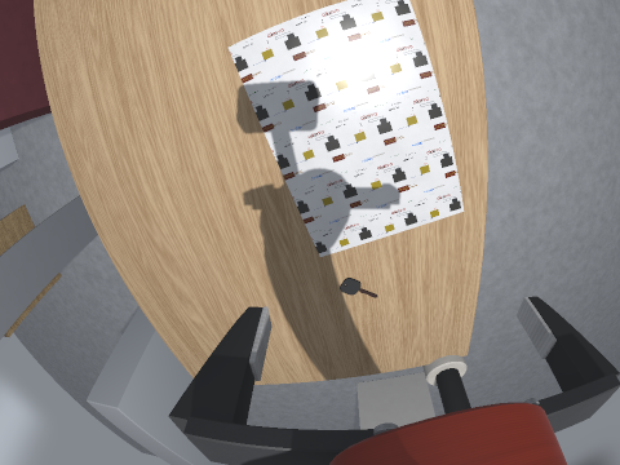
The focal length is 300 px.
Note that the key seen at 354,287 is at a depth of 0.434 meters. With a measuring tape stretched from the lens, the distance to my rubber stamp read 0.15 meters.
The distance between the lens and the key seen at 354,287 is 0.434 meters.
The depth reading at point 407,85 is 0.297 meters.
